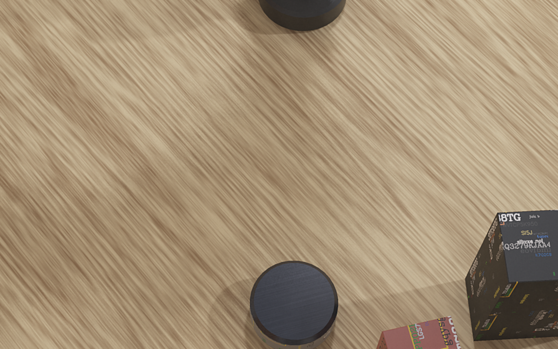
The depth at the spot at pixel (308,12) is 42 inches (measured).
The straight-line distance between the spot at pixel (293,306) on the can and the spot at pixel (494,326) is 7 inches.
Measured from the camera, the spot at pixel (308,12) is 42 inches away.
